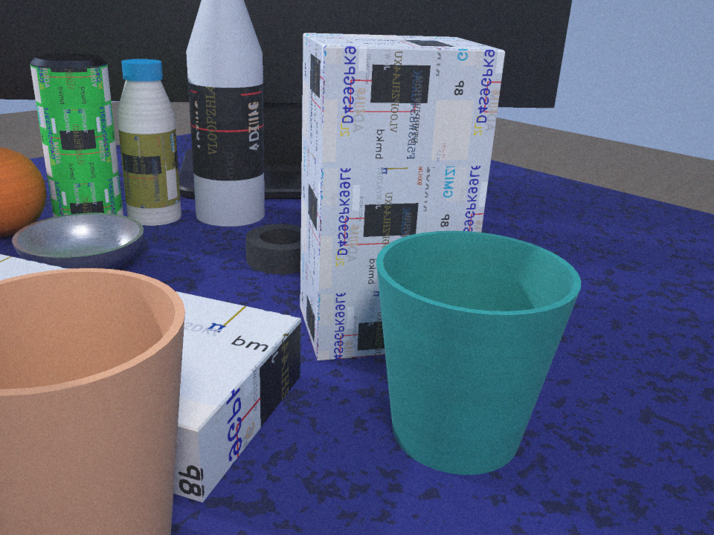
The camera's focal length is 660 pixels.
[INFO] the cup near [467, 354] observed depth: 25.6 cm
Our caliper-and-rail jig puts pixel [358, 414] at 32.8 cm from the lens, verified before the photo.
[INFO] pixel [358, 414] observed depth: 32.8 cm
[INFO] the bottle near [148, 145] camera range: 52.3 cm
